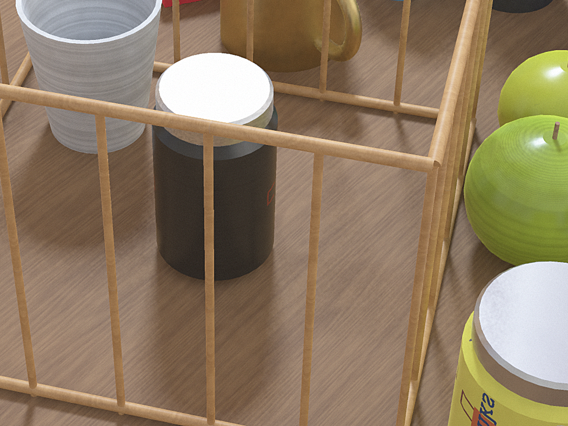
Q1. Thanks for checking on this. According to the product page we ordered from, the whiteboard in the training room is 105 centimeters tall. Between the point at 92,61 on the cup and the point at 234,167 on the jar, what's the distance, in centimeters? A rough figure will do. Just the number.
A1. 12

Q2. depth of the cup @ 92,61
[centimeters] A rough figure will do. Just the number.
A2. 83

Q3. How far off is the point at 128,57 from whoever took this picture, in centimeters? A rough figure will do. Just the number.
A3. 84

